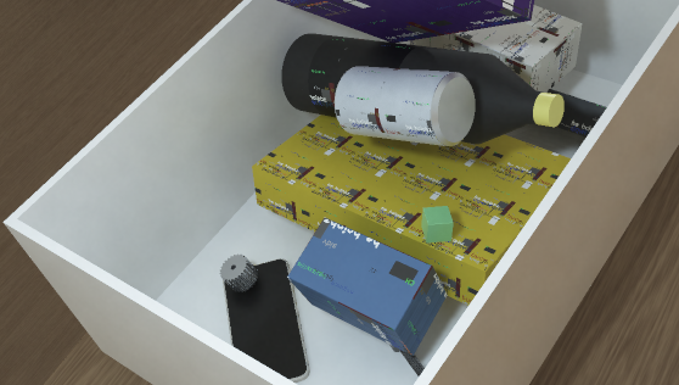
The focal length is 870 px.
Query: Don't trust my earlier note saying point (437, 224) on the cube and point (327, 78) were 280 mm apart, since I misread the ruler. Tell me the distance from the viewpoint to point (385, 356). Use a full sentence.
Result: Point (385, 356) has a depth from the camera of 845 mm.
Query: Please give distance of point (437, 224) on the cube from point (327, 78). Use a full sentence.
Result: In the real scene, point (437, 224) on the cube and point (327, 78) are separated by 218 mm, point to point.
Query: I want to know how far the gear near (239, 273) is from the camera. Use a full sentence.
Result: The camera is separated from the gear near (239, 273) by 897 mm.
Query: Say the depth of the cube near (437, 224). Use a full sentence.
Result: The cube near (437, 224) sits 792 mm from the camera.
